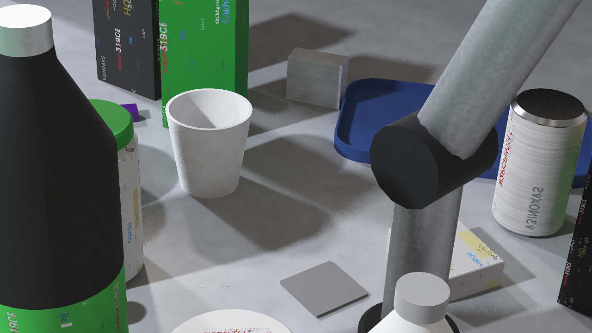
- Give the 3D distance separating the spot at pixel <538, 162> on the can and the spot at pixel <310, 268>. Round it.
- Approximately 22 cm
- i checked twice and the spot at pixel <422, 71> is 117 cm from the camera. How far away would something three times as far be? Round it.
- 351 cm
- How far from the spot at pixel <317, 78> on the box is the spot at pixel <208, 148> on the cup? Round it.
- Approximately 23 cm
